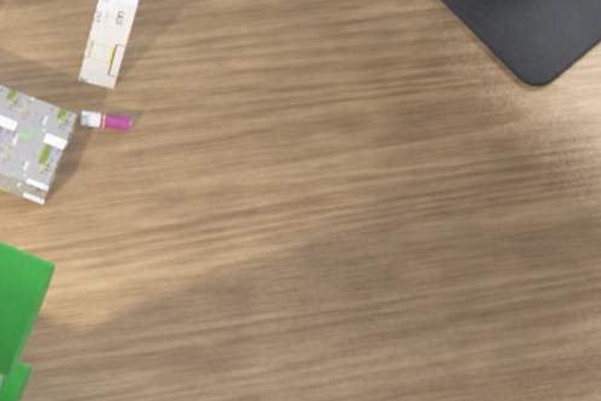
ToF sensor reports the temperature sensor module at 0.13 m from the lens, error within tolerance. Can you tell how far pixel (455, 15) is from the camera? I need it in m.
4.12 m
